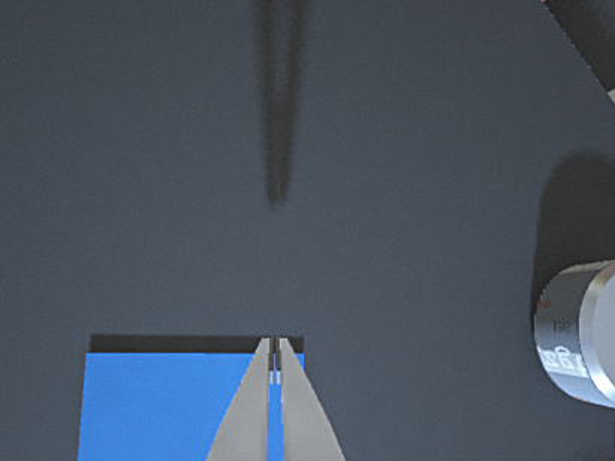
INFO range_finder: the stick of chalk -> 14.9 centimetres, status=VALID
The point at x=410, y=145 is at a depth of 22.8 centimetres.
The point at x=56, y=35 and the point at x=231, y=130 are 9.6 centimetres apart.
